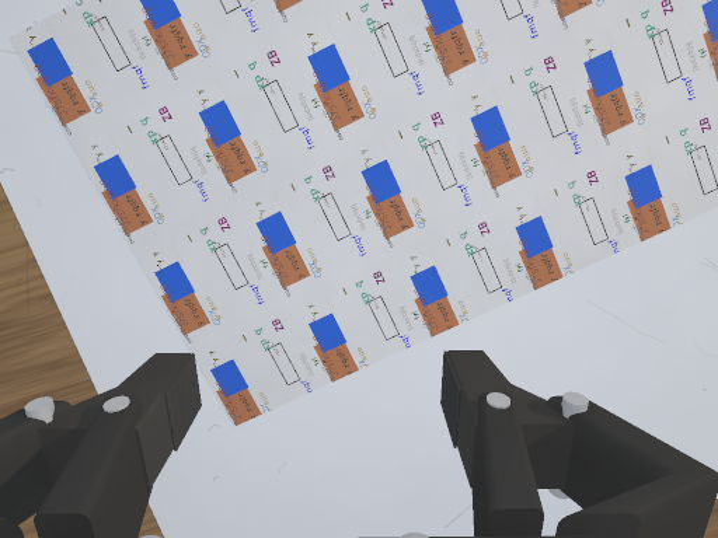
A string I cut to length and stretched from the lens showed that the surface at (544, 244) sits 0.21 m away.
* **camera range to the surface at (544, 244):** 0.21 m
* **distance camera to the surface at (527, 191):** 0.205 m
